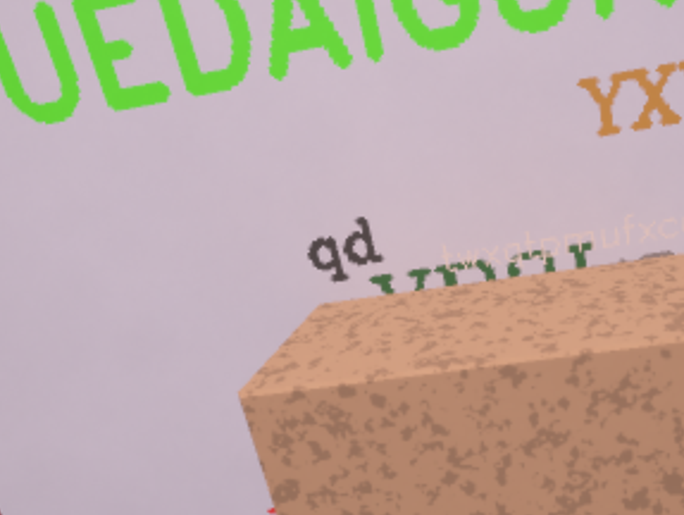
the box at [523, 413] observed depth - 4.6 inches
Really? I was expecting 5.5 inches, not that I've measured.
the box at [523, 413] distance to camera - 4.6 inches
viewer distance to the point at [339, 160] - 6.9 inches
